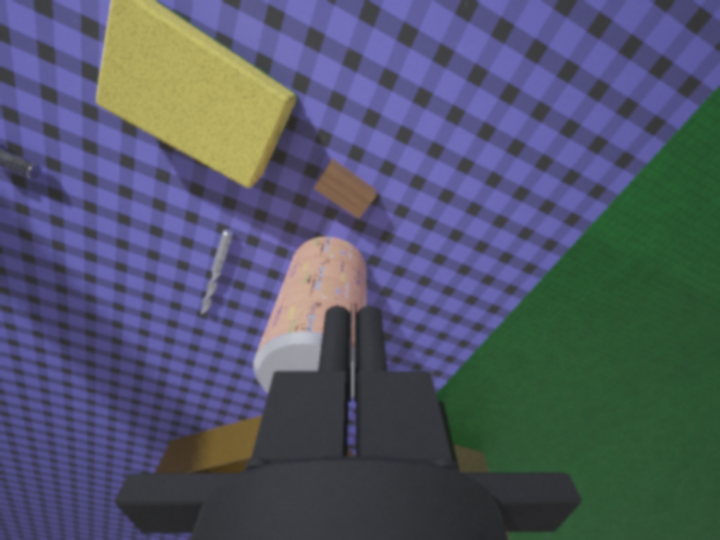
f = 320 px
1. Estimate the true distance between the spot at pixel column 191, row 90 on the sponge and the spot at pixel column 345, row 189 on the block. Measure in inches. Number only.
4.3
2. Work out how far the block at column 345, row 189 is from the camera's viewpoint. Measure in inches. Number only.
9.2
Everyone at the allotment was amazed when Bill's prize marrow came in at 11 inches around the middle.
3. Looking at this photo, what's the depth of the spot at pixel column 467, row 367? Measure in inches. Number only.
63.9
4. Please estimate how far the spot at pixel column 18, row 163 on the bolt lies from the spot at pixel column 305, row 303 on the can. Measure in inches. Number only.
9.3
